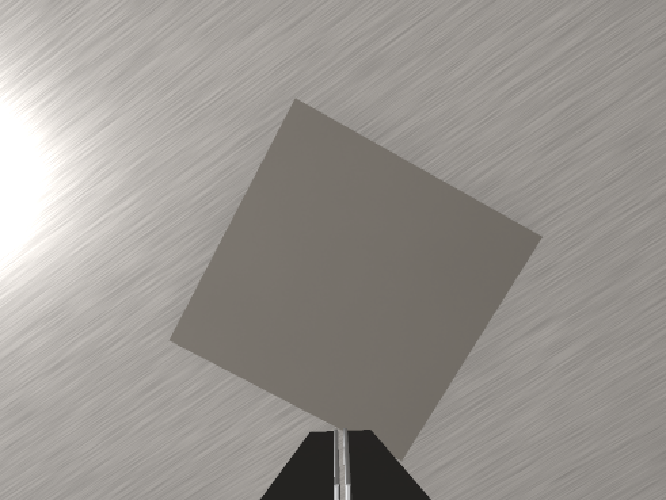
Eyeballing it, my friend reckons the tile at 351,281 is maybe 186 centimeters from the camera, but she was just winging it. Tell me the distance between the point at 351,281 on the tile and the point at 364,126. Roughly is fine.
5 centimeters
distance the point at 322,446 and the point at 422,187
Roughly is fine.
9 centimeters
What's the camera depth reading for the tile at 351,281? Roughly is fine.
15 centimeters
